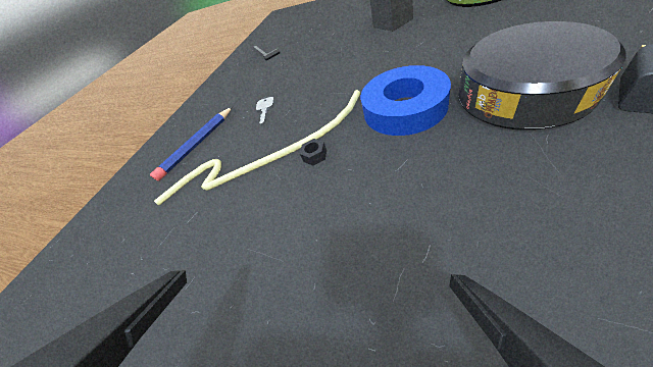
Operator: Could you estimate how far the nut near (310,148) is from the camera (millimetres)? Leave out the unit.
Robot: 213
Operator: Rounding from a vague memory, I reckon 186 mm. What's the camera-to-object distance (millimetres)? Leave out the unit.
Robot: 213
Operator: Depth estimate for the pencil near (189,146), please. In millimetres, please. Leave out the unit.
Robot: 268
